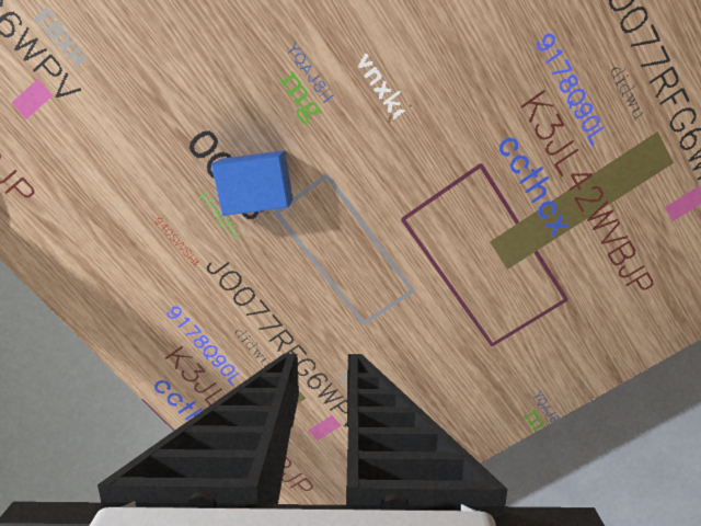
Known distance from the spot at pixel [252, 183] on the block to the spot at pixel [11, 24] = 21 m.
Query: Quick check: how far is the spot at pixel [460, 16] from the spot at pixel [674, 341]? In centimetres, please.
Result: approximately 34.5cm
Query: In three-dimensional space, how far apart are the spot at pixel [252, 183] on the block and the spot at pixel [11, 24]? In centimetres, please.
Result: Roughly 21.3cm. The 21 m figure must have the wrong number or unit.
